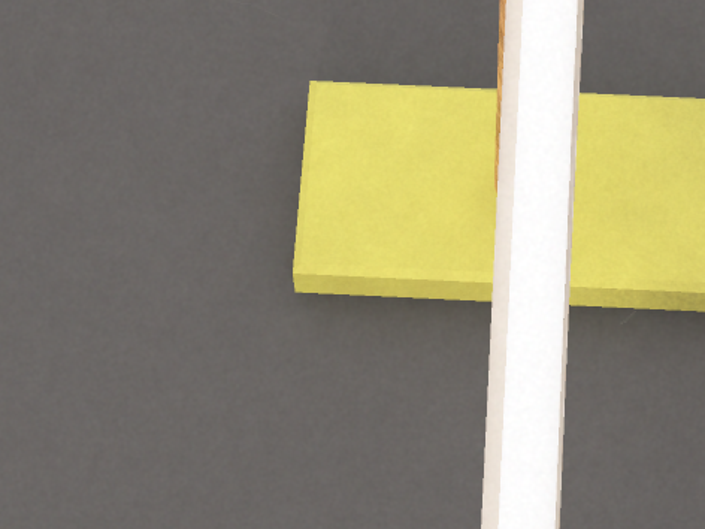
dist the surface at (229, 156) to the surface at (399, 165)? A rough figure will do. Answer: about 5 cm
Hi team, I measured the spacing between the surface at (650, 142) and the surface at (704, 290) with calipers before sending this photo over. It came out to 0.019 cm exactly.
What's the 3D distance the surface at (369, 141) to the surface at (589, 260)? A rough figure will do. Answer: about 6 cm
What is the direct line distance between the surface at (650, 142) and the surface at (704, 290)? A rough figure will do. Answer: I think there's been a mix-up: it looks like 4 cm, not 0.019 cm.
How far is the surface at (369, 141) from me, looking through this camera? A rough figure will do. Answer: about 60 cm
